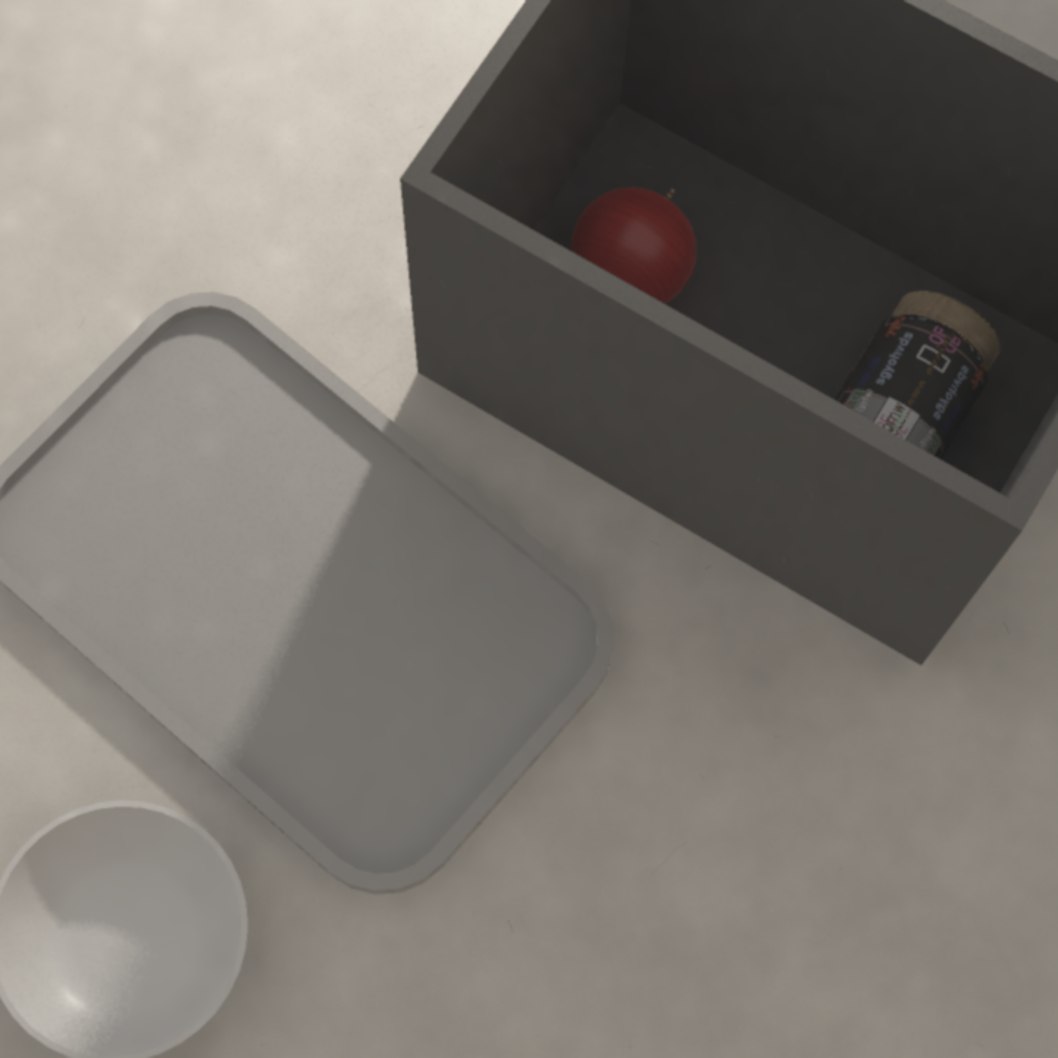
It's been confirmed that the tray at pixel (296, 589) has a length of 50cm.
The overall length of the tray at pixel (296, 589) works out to 50cm.
